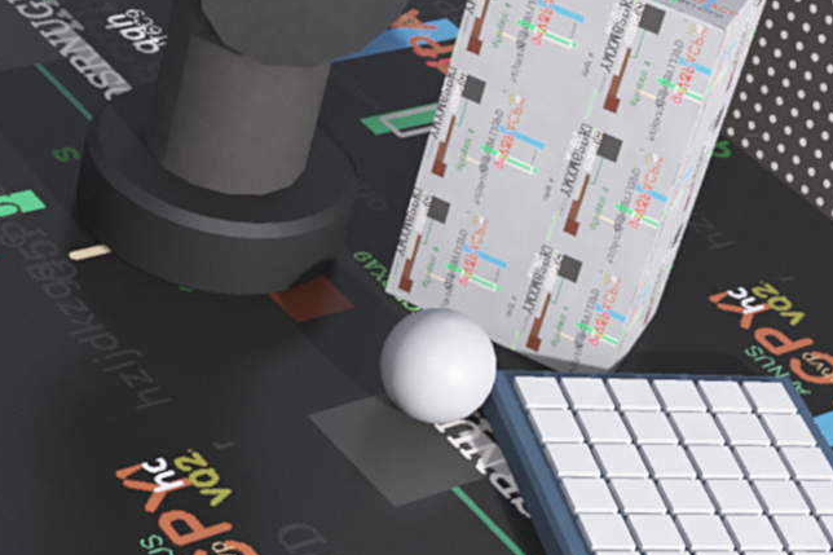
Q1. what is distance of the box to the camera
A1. Approximately 0.954m

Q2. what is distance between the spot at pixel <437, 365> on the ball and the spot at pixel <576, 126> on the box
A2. Approximately 0.104m

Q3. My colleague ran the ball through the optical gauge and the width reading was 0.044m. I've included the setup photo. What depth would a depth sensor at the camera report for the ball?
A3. Approximately 0.986m

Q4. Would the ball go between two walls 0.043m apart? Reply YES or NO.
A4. NO

